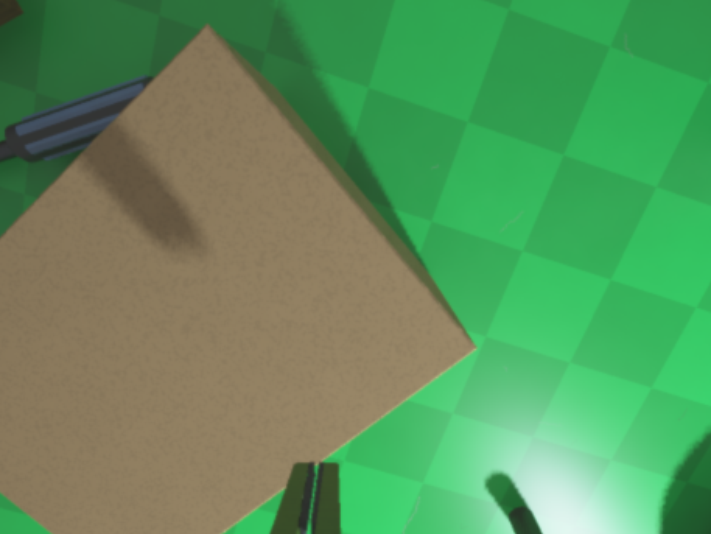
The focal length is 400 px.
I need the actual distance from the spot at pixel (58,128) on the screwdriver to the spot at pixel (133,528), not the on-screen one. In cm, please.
17.6 centimeters
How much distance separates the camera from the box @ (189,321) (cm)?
13 centimeters
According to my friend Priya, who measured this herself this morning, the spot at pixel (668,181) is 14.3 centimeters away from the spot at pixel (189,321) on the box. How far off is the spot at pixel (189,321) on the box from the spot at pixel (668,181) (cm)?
14.3 centimeters
